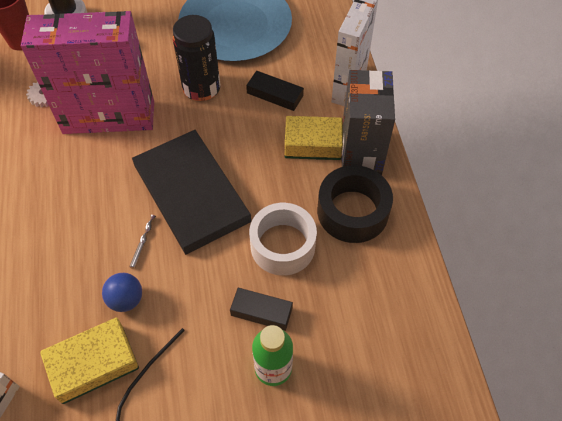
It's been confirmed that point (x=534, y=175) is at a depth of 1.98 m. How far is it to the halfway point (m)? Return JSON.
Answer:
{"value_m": 0.99}
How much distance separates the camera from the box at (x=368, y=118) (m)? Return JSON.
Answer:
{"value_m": 0.941}
